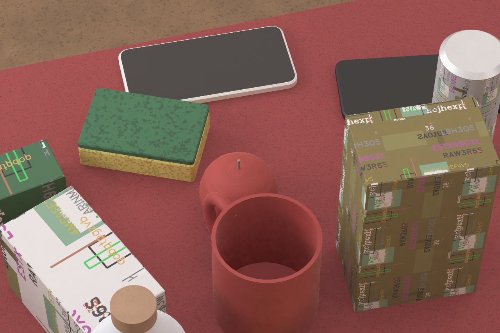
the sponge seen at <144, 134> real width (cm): 7
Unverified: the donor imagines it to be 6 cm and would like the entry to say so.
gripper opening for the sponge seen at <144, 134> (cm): 7
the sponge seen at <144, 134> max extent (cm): 10
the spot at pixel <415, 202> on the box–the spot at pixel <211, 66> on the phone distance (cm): 31
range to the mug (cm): 123
